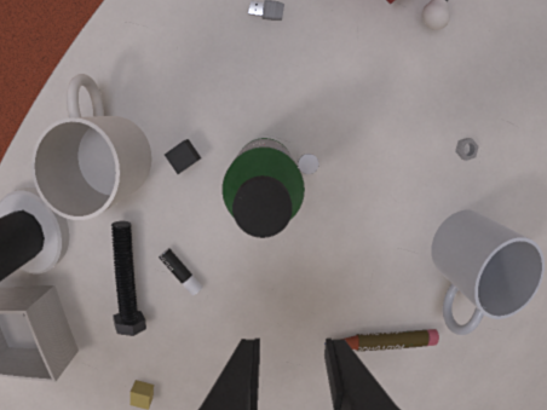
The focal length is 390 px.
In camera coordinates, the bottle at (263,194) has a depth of 7.5 inches.
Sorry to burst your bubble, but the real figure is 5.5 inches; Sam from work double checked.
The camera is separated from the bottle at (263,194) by 5.5 inches.
